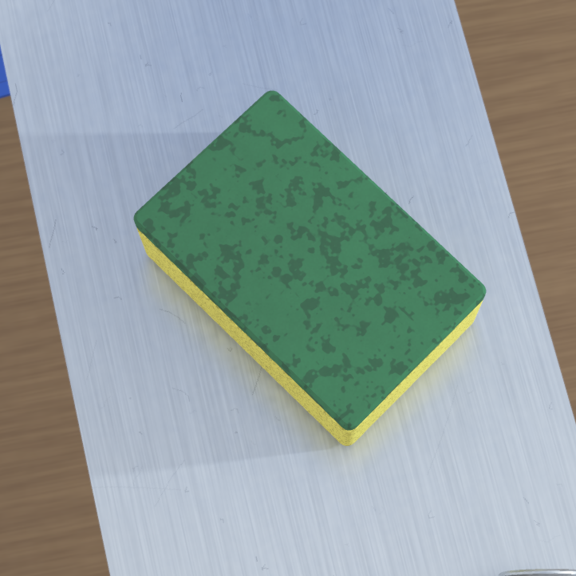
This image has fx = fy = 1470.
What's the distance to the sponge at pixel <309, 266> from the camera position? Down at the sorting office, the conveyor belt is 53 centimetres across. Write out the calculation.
Real size: about 9.6 cm
Opposite edges: (198, 155), (422, 373)
Apparent size = sqrt((422 - 198)^2 + (373 - 155)^2) = 313 px
Depth = focal length * real size / apparent size = 1470 * 9.6 / 313 = 45.1 cm
